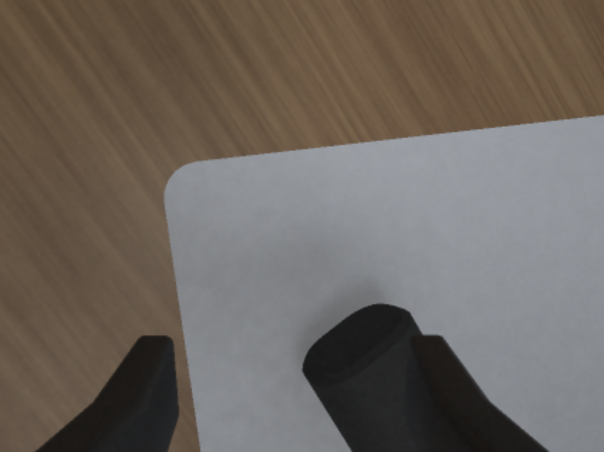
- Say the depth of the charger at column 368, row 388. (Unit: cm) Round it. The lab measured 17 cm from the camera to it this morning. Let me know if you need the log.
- 17 cm
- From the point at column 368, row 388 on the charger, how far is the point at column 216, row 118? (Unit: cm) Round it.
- about 12 cm
